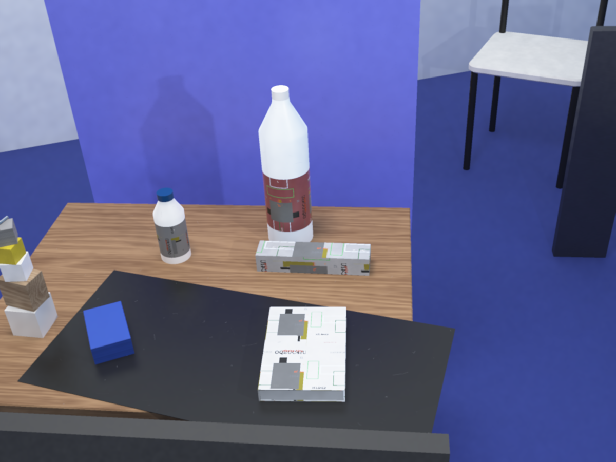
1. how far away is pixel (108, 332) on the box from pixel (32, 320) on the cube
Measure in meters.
0.138 m
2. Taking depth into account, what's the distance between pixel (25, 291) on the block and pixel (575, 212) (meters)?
1.833 m
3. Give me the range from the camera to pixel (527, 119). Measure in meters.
3.402 m
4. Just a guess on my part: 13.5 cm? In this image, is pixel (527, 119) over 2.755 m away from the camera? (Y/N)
Y
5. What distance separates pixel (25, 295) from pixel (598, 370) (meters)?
1.595 m
